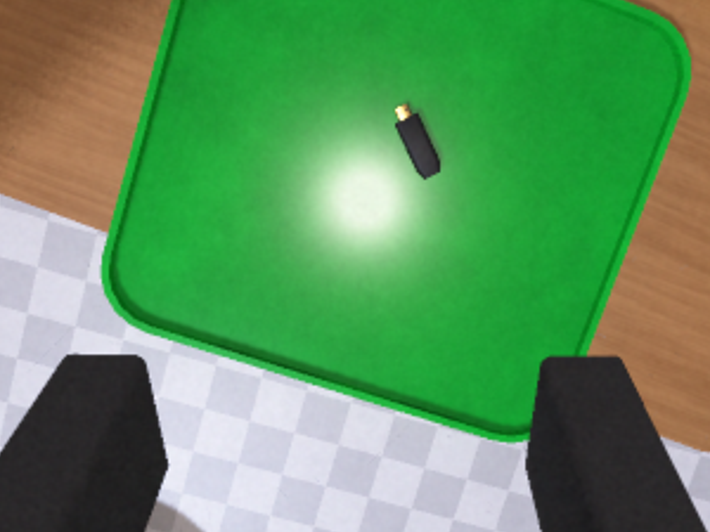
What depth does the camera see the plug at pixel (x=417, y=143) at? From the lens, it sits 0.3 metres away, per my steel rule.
The distance between the lens and the plug at pixel (x=417, y=143) is 0.3 metres.

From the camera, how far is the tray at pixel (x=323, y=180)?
The distance from the camera to the tray at pixel (x=323, y=180) is 0.307 metres.

